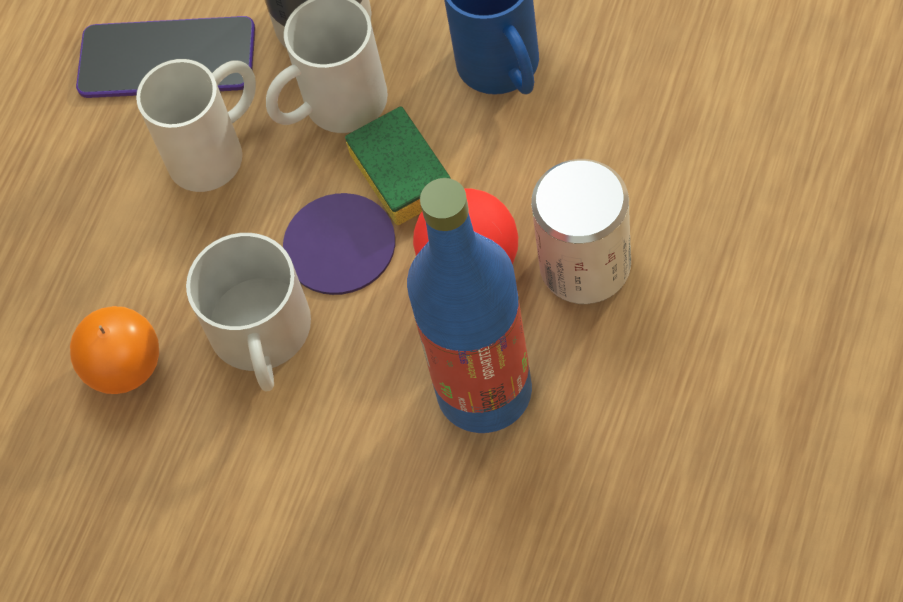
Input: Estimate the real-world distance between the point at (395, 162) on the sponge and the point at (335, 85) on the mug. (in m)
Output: 0.08 metres
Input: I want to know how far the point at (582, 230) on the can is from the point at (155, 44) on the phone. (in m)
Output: 0.47 metres
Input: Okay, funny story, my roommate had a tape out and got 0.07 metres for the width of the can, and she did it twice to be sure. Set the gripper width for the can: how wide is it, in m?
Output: 0.07 metres
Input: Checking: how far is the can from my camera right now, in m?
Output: 1.34 metres
